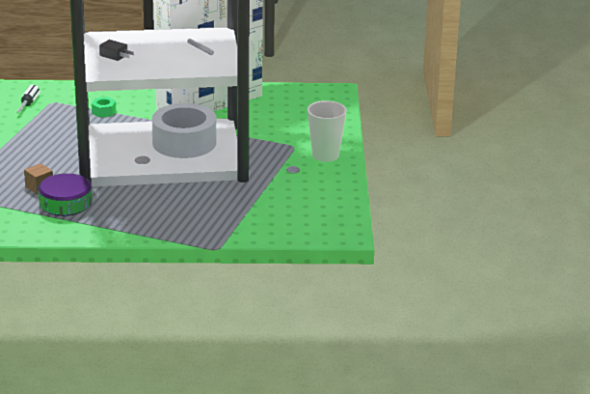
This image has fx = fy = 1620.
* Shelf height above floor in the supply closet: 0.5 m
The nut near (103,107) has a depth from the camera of 2.9 m.
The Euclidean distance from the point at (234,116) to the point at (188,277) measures 0.9 m.
